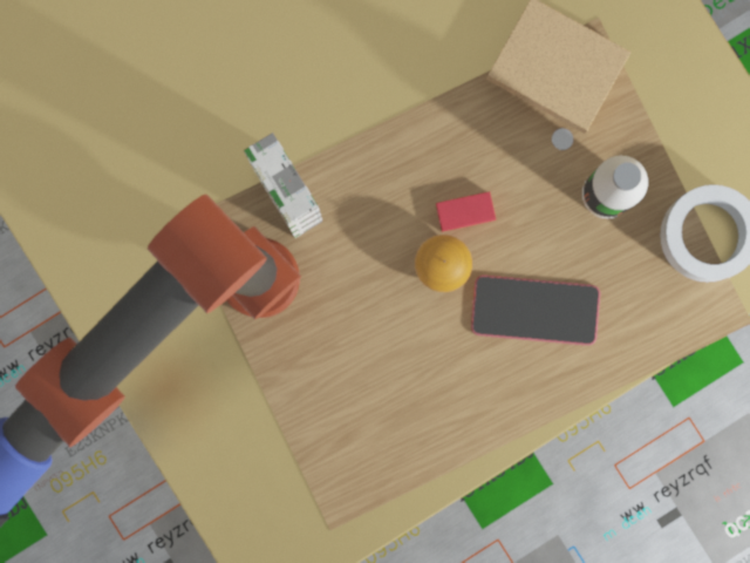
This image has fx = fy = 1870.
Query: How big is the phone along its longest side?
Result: 0.15 metres.
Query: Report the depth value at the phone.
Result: 2.19 metres.
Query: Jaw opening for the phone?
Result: 0.07 metres.
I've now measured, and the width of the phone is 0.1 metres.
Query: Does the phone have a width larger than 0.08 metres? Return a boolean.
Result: True
